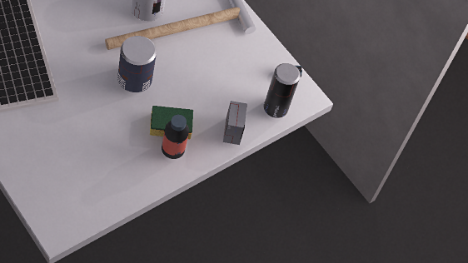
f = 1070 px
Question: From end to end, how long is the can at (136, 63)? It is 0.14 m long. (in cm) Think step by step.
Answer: Real span: about 14.0 cm (as stated)
So the length is 14.0 cm.
